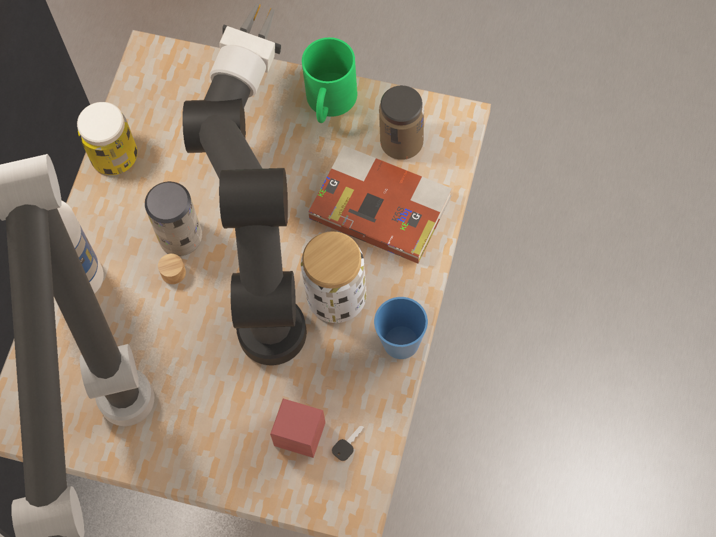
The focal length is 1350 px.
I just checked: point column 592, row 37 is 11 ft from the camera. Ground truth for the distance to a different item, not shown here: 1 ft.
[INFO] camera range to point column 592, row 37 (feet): 11
